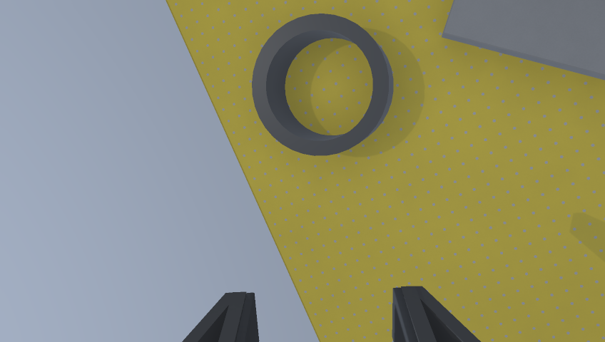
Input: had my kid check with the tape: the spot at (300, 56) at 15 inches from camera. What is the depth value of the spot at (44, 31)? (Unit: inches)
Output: about 23.2 inches
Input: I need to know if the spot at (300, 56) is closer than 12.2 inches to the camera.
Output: no
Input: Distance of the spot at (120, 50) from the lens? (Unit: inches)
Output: about 28.7 inches
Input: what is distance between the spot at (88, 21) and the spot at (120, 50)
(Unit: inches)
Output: about 2.4 inches
